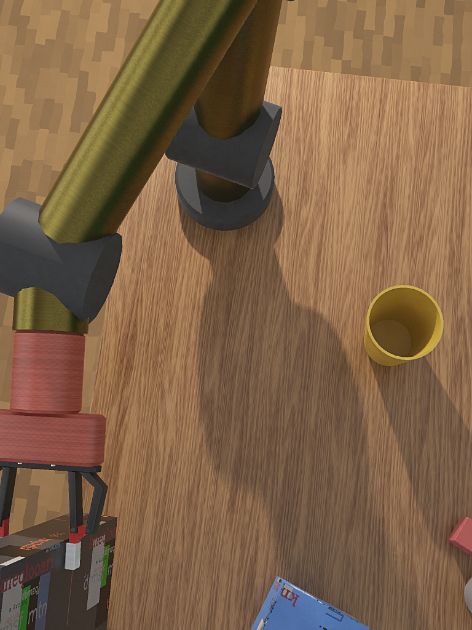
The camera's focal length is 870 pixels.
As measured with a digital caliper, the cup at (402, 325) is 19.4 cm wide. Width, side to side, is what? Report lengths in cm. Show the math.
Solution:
Physical size = 19.4 cm (your figure)
Answer: 19.4 cm
